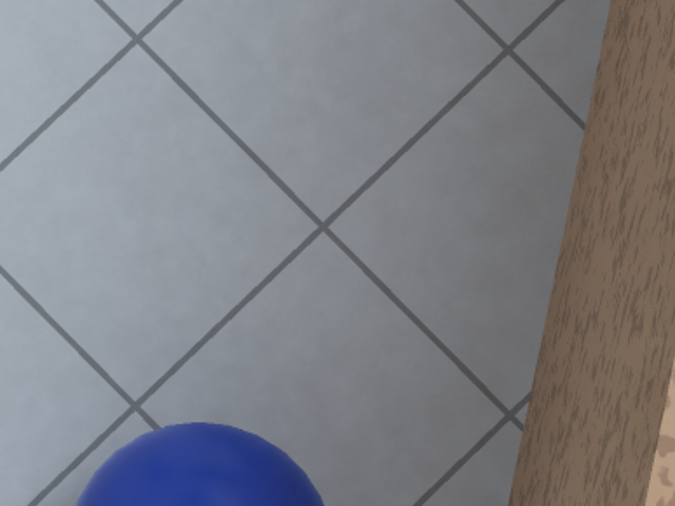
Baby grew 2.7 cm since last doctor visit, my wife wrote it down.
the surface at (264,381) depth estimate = 118.2 cm.
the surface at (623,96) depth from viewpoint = 115.1 cm.
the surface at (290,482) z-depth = 114.5 cm.
